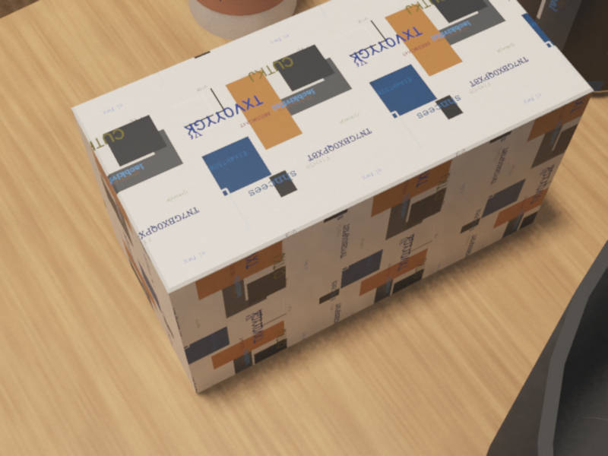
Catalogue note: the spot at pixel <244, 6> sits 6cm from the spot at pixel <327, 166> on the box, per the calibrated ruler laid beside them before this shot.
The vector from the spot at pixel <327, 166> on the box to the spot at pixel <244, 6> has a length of 6cm.
